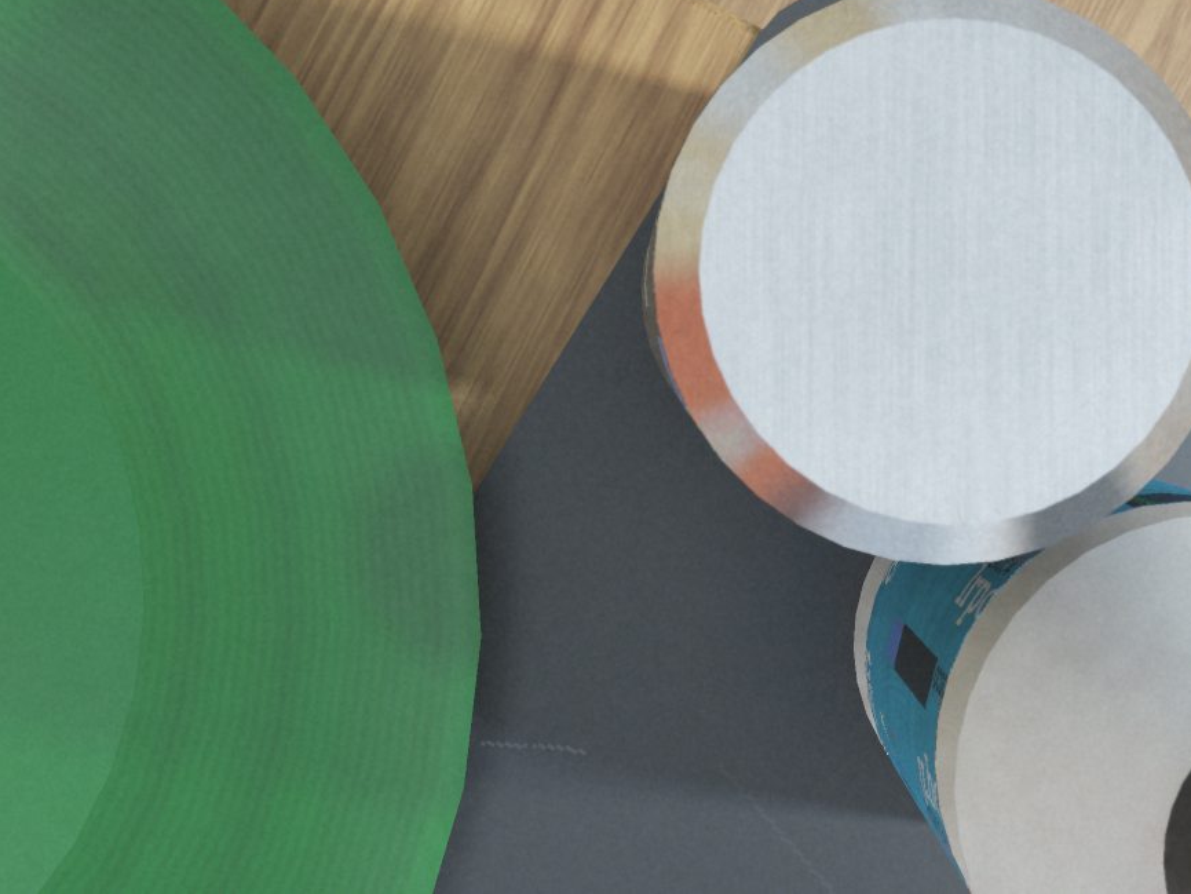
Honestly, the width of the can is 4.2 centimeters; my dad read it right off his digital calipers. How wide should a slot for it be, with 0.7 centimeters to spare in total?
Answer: Going by the figure you gave, it's 4.9 centimeters.
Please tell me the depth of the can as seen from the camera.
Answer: 13.6 centimeters from the camera.
